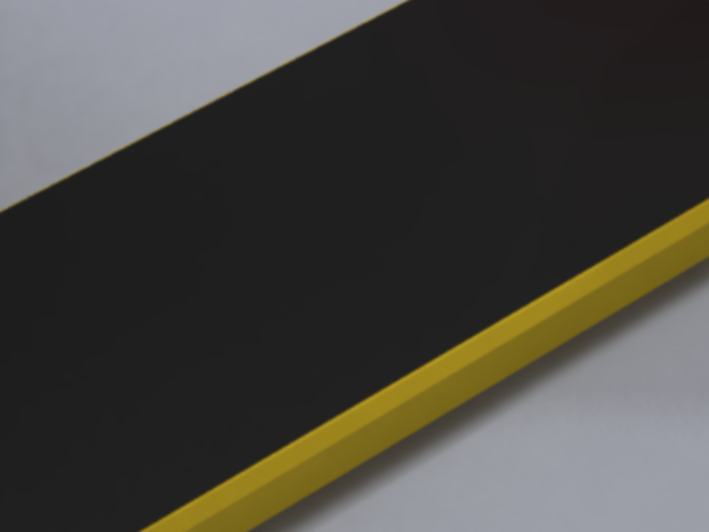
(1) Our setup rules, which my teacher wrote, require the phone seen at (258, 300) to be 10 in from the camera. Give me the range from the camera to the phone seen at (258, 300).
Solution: About 11.5 in.
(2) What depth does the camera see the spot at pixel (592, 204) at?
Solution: About 11.7 in.
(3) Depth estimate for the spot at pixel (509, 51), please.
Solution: About 12.8 in.
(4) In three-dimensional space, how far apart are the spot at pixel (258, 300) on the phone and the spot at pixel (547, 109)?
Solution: About 1.9 in.
